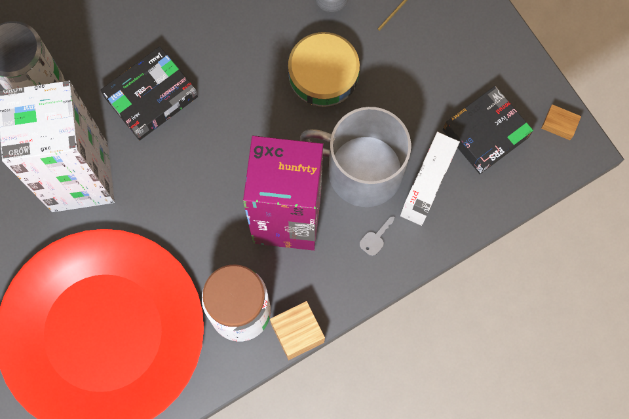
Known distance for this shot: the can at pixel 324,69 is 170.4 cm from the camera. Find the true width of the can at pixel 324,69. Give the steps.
Depth = 170.4 cm (given)
Opposite edges: (288, 69), (359, 69)
Size in pixels = 359 - 288 = 71 px
Focal length ≈ 1030 px
True size = depth · size in pixels / focal length = 170.4 · 71 / 1030 = 11.7 cm
